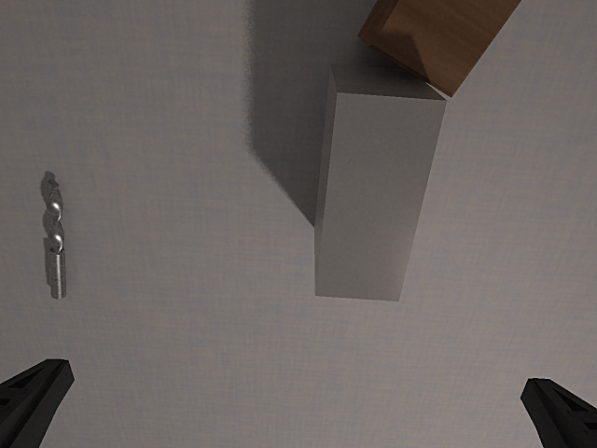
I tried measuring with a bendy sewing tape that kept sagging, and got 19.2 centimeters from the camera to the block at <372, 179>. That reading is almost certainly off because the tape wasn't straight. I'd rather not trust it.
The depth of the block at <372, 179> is 13.9 centimeters.
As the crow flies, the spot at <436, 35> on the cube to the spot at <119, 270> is 18.9 centimeters.
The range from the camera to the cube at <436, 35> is 13.3 centimeters.
